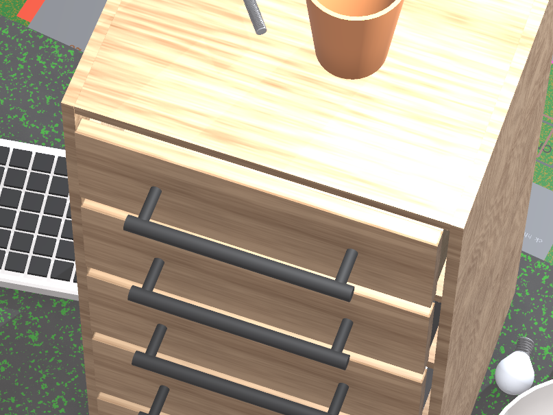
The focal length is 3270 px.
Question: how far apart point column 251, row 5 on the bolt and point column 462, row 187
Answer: 19 centimeters

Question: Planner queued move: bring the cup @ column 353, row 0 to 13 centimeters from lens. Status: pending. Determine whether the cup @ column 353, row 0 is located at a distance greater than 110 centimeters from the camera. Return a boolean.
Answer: true

